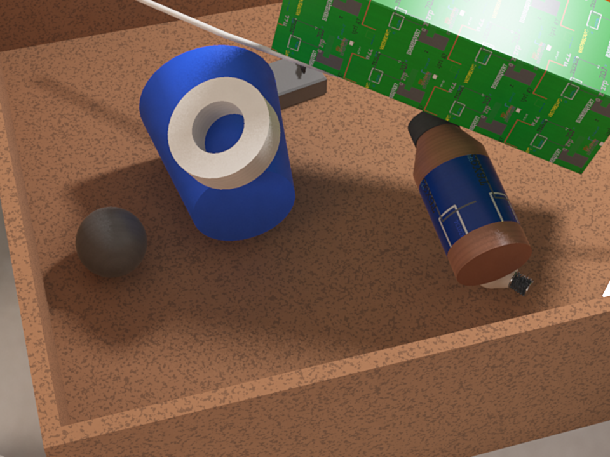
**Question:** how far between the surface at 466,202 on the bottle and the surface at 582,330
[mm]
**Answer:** Around 123 mm.

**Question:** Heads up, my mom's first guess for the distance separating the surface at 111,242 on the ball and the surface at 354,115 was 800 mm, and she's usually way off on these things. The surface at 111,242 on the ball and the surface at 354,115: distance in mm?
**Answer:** Approximately 209 mm.

